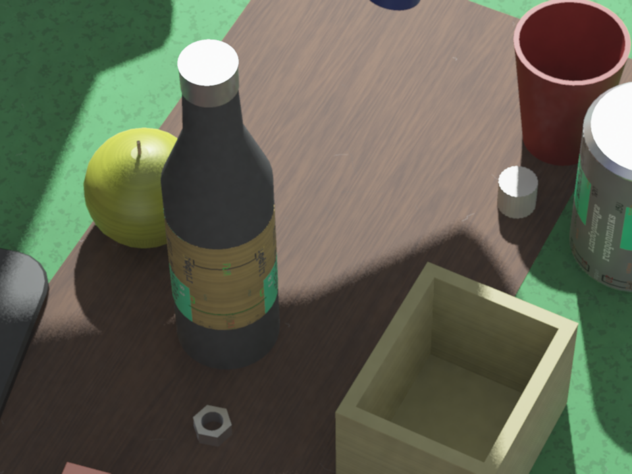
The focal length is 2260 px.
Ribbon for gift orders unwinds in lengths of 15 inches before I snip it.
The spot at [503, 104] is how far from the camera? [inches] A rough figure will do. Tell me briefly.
The distance from the camera to the spot at [503, 104] is 55 inches.
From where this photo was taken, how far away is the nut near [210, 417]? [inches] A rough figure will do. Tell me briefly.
The distance from the camera to the nut near [210, 417] is 50 inches.
